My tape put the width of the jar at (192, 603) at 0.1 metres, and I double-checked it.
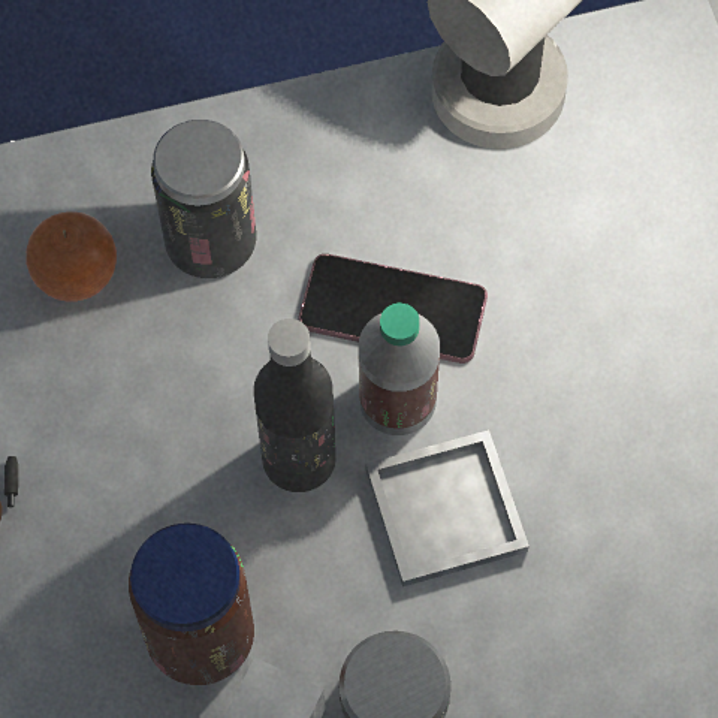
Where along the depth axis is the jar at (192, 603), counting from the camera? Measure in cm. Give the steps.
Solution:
Actual span ~ 10.0 cm (given)
Edges: (136, 615), (248, 592)
Apparent span = sqrt((248 - 136)**2 + (615 - 592)**2) = 114 px
Focal length ~ 2090 px
Distance = focal length * actual span / apparent span = 2090 * 10.0 / 114 = 183.3 cm
